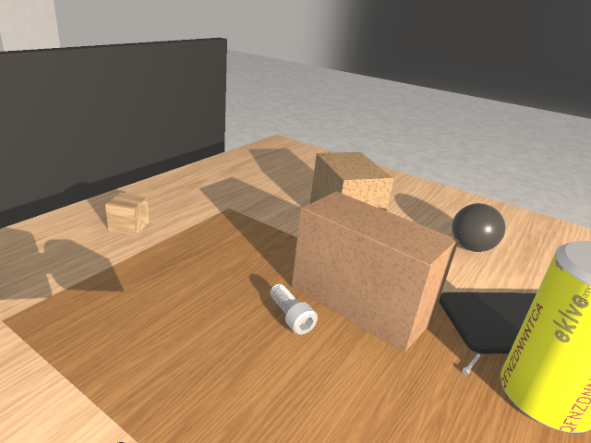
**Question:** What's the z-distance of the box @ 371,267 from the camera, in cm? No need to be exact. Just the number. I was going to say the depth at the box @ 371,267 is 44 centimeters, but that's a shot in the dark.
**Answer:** 36

